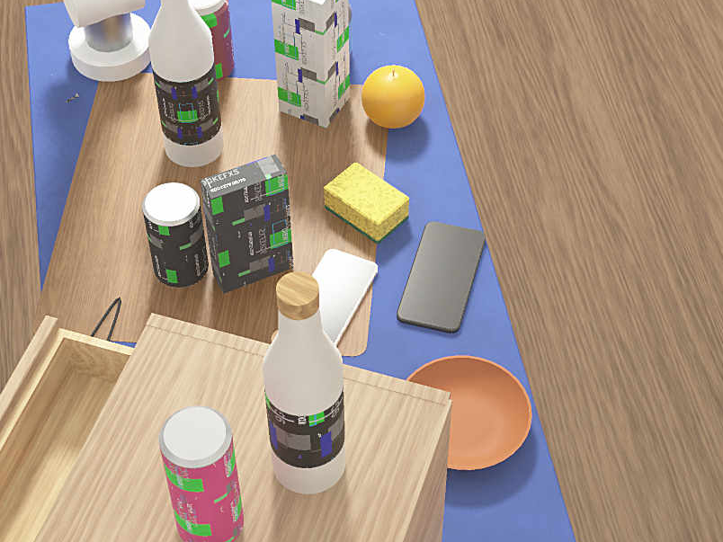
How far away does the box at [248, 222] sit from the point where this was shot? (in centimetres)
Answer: 169.8
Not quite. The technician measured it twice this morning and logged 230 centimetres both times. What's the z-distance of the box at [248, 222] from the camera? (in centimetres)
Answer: 230
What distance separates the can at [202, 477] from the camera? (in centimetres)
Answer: 145.1
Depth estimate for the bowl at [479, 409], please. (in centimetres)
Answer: 225.6
